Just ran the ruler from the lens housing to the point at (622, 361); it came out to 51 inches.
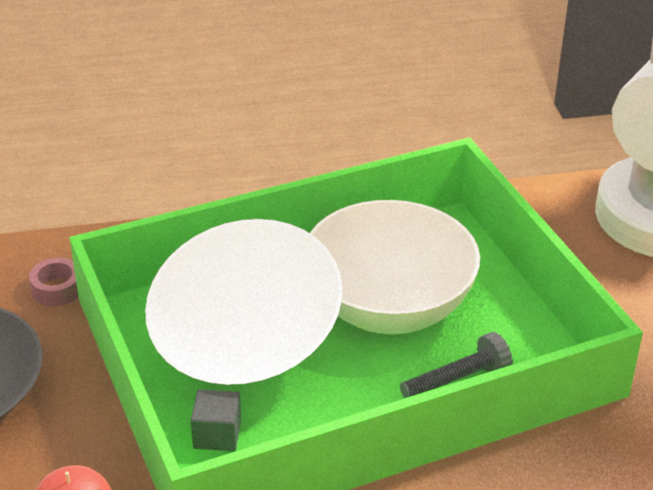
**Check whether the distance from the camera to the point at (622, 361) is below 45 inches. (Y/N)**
N

